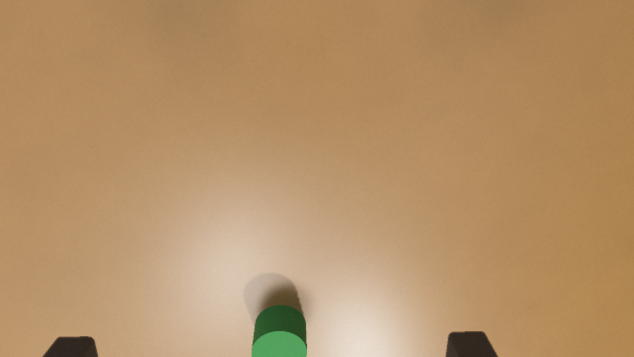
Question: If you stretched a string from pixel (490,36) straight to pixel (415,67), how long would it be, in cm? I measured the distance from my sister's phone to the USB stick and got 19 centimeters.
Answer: 3 centimeters

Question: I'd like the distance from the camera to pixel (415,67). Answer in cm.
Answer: 19 centimeters

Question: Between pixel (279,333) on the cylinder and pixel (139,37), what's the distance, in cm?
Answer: 15 centimeters

